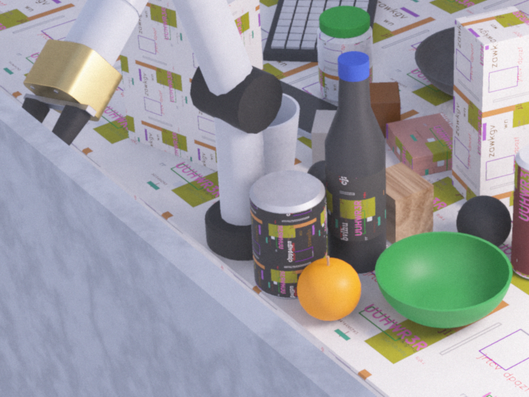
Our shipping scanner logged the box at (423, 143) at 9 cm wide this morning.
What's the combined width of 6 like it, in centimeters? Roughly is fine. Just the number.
54
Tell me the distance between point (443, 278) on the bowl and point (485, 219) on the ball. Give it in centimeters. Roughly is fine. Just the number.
10
